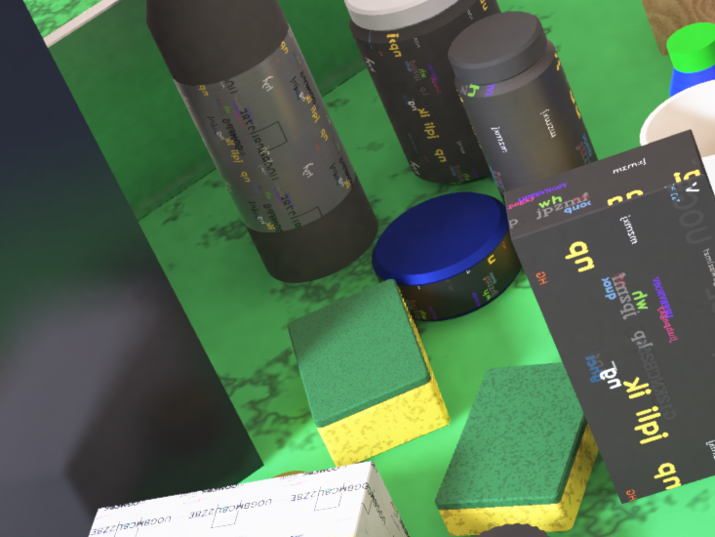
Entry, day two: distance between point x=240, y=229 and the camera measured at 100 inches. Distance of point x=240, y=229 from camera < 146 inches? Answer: yes
